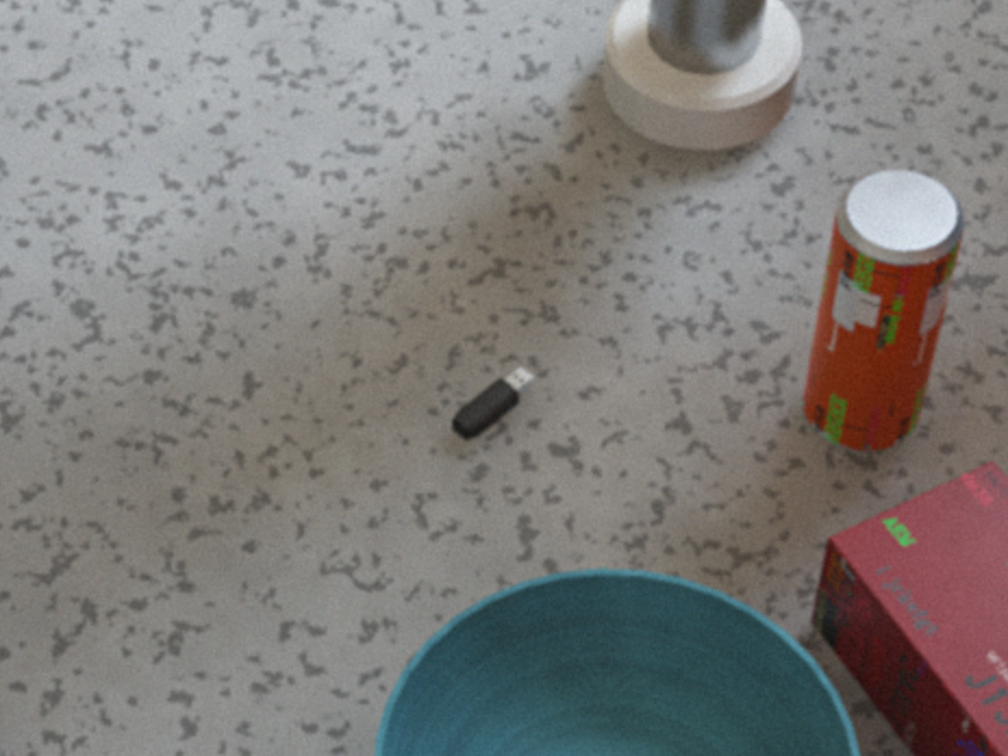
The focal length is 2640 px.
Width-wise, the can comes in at 5.1 centimetres.
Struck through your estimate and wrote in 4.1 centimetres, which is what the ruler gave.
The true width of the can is 4.1 centimetres.
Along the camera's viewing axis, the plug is 96.2 centimetres out.
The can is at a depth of 89.1 centimetres.
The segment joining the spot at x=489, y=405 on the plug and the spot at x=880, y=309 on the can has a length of 15 centimetres.
